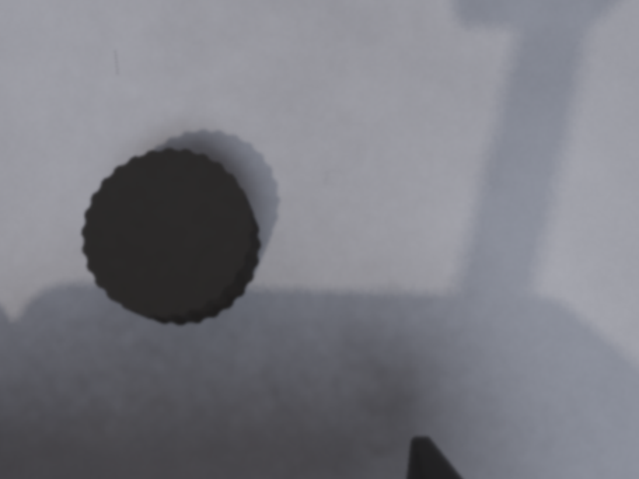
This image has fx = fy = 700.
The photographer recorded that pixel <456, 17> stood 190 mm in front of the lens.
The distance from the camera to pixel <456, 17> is 190 mm.
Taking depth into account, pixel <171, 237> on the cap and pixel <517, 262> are 84 mm apart.
